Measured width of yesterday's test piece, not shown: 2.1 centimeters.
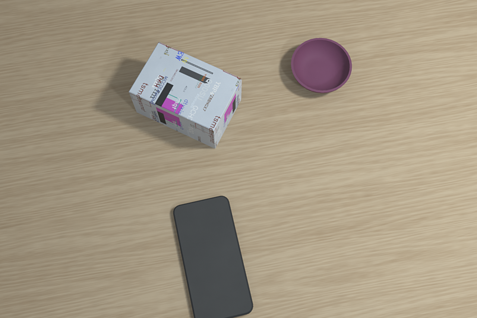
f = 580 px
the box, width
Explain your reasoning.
Distance from the camera: about 74.3 cm
Edges: (140, 72), (232, 115)
Size in pixels = sqrt((232 - 140)^2 + (115 - 72)^2) = 102 px
Physical size = distance from the camera * size in pixels / focal length = 74.3 * 102 / 580 = 13.1 cm
